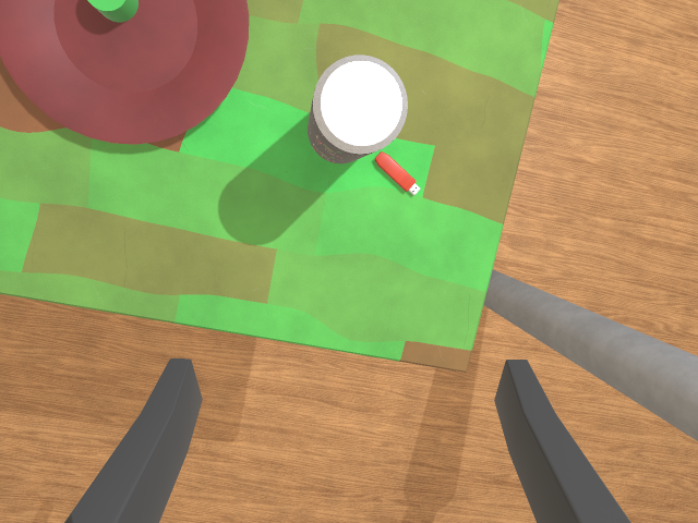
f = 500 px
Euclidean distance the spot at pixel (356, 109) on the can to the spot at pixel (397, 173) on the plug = 14.1 cm.
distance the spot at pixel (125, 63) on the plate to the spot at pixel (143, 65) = 1.3 cm.
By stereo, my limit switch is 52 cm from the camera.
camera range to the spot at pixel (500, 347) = 136.6 cm.
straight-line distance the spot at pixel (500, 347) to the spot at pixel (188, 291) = 112.2 cm.
